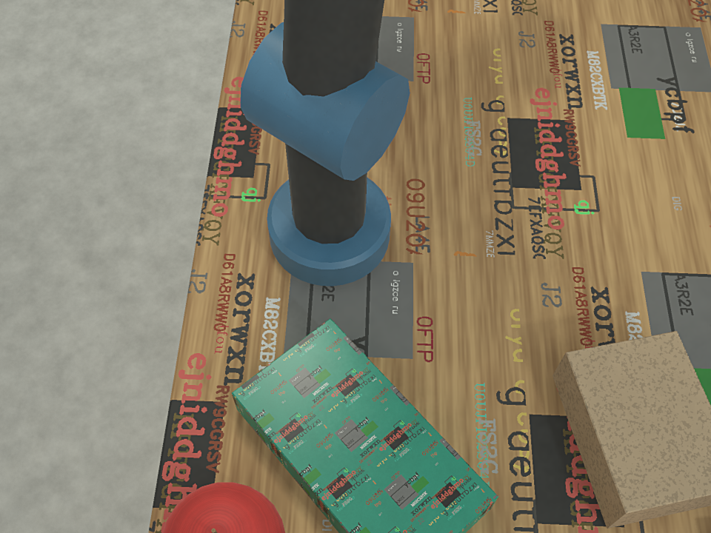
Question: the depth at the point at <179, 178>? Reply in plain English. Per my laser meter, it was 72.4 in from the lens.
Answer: It's 72.4 in away.

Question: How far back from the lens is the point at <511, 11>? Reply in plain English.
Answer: 32.8 in from the camera.

